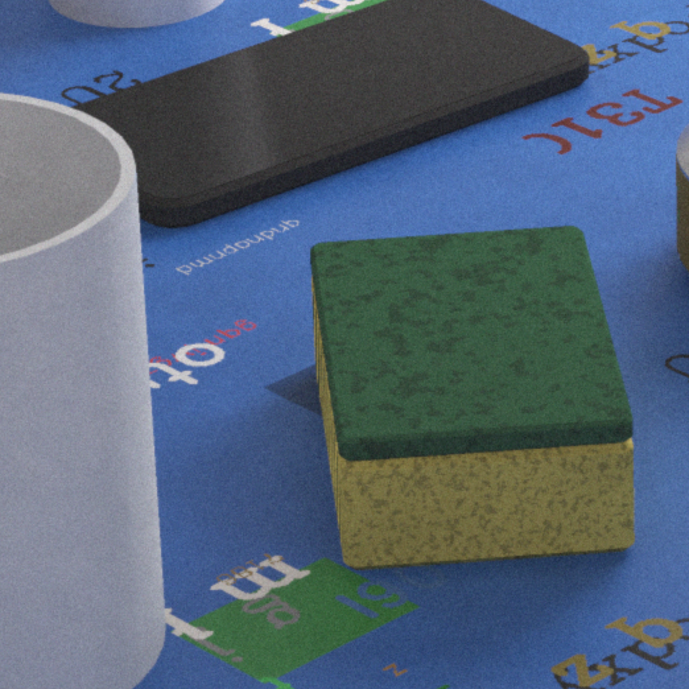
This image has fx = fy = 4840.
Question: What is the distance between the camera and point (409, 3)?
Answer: 1343 mm.

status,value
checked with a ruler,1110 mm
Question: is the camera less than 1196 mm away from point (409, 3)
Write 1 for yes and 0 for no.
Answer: 1

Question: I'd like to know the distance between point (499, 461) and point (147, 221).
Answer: 166 mm.

